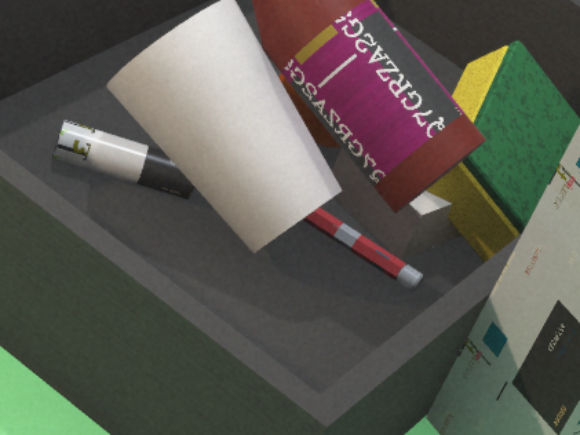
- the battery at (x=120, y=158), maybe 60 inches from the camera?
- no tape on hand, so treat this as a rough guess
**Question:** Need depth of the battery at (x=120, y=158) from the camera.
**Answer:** 35 inches

